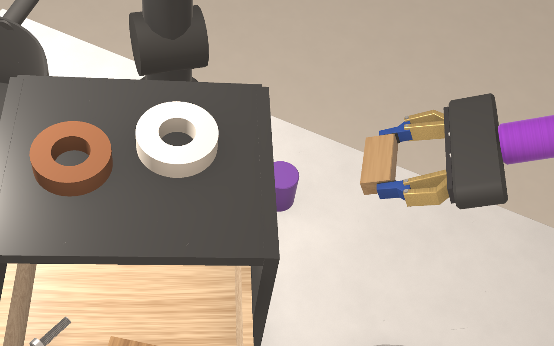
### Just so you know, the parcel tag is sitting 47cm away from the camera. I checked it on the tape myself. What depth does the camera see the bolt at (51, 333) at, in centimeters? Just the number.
64

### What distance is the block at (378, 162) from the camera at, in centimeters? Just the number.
83

